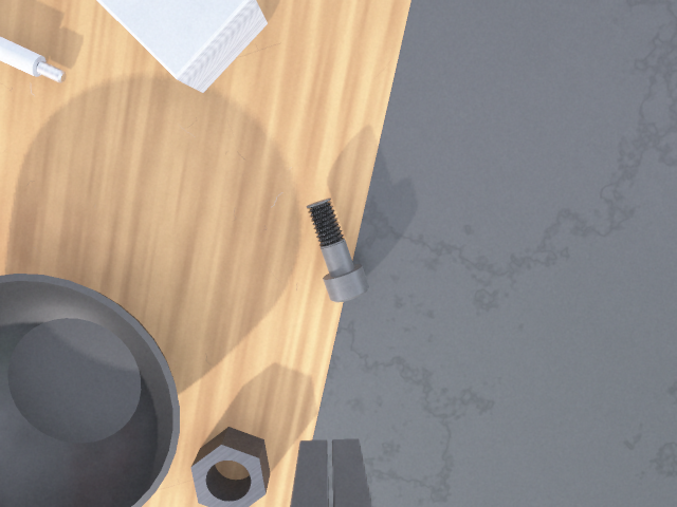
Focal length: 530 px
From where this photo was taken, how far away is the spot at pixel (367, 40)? roughly 0.227 metres
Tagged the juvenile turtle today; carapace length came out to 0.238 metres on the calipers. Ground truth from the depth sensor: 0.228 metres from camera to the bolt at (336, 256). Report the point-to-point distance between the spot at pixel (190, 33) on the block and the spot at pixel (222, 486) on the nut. roughly 0.203 metres
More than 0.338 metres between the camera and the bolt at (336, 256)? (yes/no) no
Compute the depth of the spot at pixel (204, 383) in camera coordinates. roughly 0.254 metres
